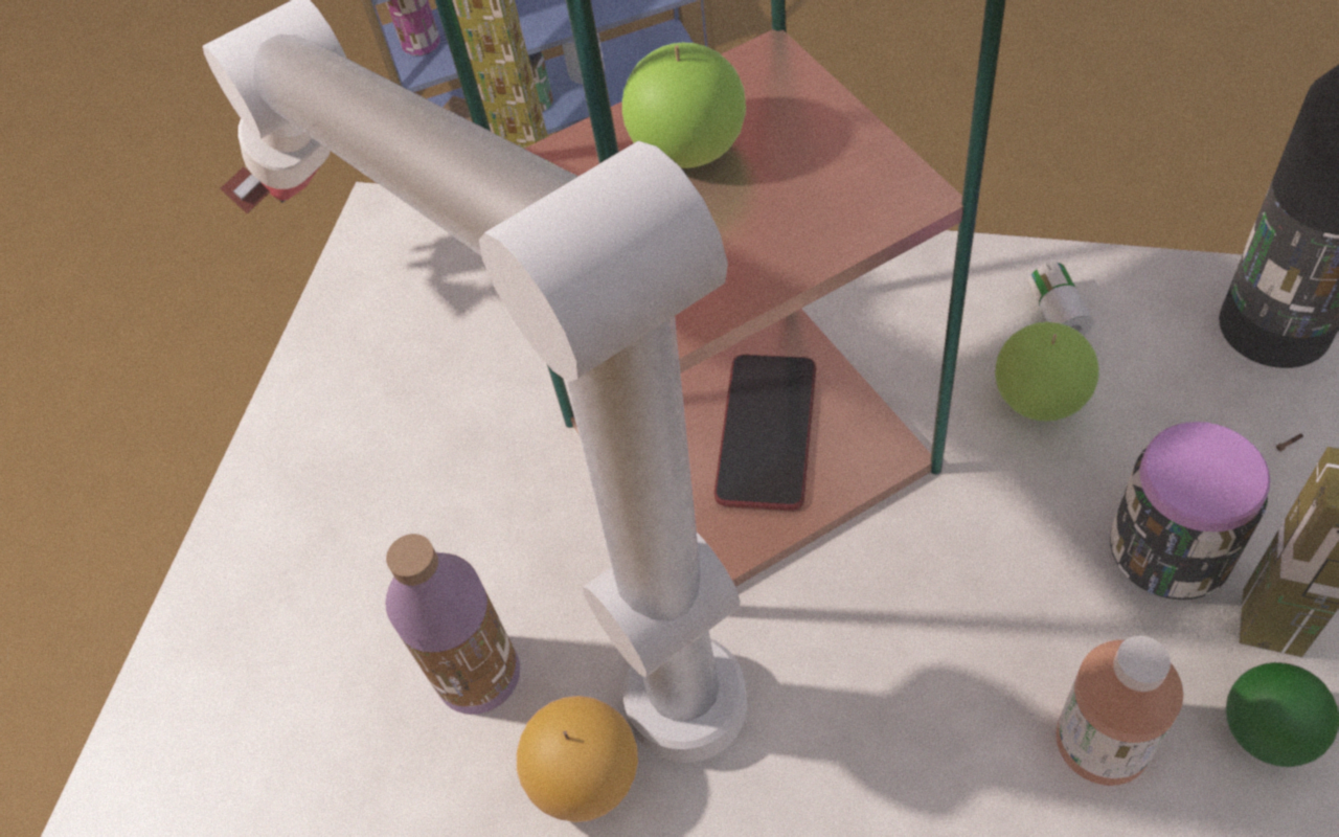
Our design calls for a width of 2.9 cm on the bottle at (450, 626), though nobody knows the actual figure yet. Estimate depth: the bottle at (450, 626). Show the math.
Real span ≈ 6.2 cm
Opposite edges: (405, 645), (490, 600)
Span in the image = √((490 − 405)² + (645 − 600)²) = 96 px
Focal length ≈ 1250 px
Depth = focal length × real span / span in the image = 1250 × 6.2 / 96 = 80.7 cm
